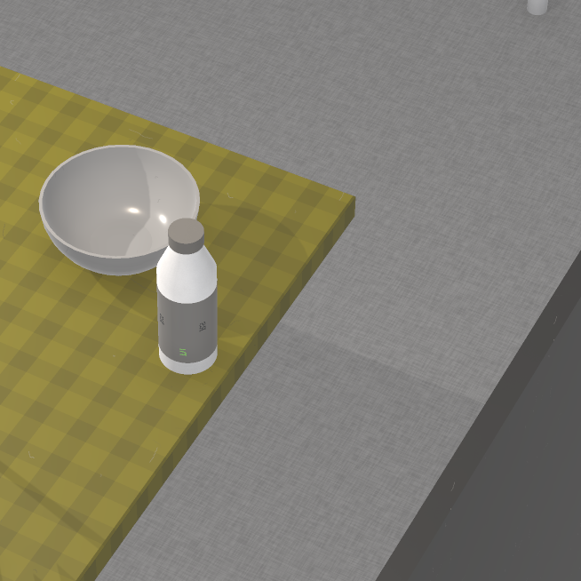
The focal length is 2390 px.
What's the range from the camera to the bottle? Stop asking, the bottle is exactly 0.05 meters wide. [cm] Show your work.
True size ≈ 5.0 cm (from the question)
Edge pixels: (157, 296), (216, 295)
Size in the image = √((216 − 157)² + (296 − 295)²) = 59 px
Distance = focal length × true size ÷ size in the image = 2390 × 5.0 ÷ 59 = 202.5 cm
